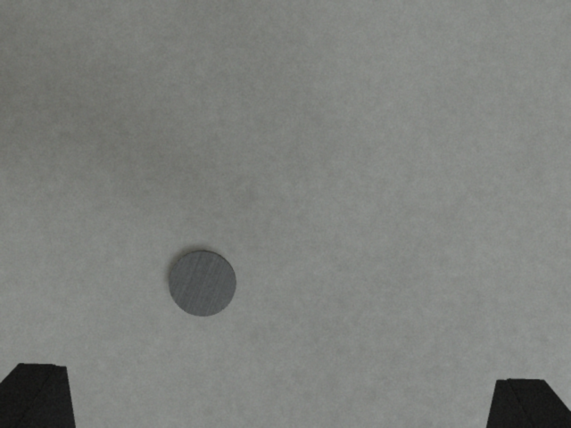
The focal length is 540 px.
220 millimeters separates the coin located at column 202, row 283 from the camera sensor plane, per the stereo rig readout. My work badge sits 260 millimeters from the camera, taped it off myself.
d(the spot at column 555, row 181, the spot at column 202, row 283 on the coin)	149 millimeters
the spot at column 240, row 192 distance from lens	218 millimeters
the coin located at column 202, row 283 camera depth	220 millimeters
